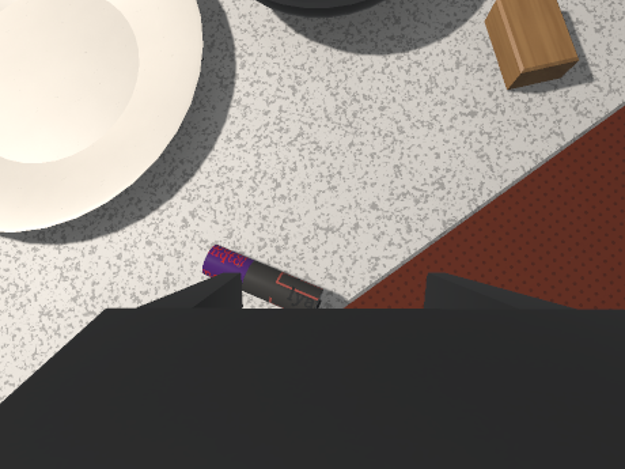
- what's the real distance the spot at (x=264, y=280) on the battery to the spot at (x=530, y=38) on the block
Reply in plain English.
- The distance is about 19.7 cm.
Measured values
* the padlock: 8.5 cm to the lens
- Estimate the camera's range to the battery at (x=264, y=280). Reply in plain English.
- 19.2 cm.
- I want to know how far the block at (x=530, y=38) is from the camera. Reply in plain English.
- Roughly 20.8 cm.
